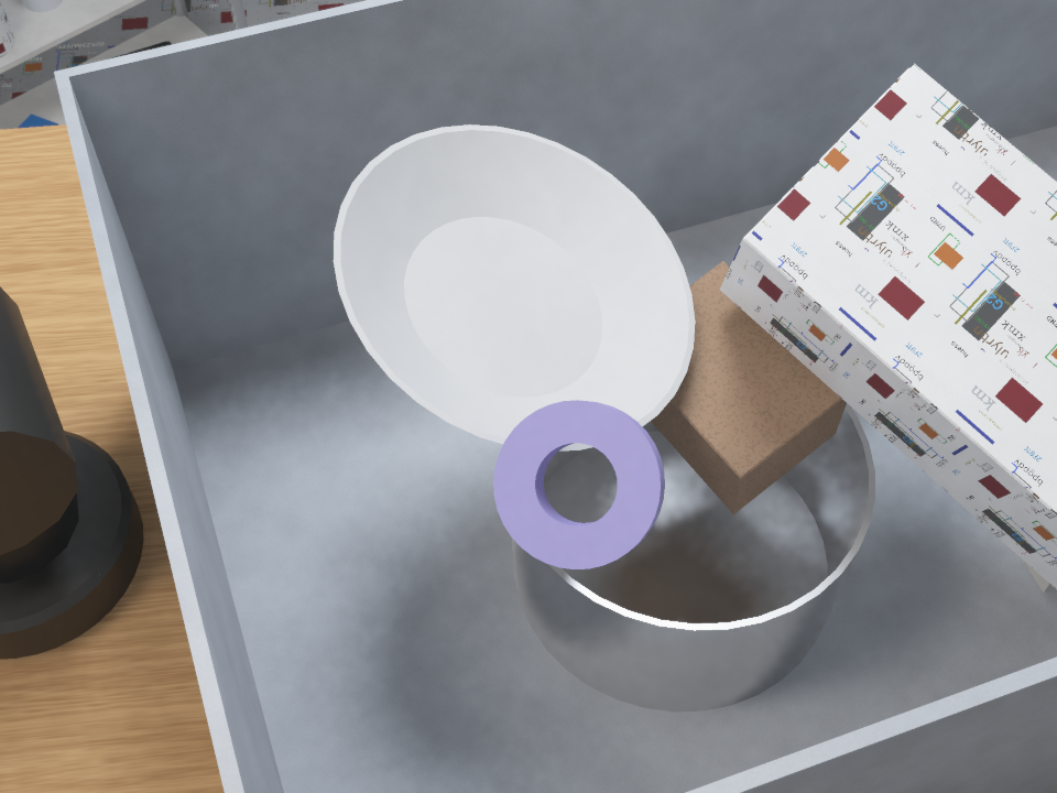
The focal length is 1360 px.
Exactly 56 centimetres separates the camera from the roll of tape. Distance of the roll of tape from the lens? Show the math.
Depth = 56.0 cm (given)
No estimate is needed, so the answer is 56.0 cm.
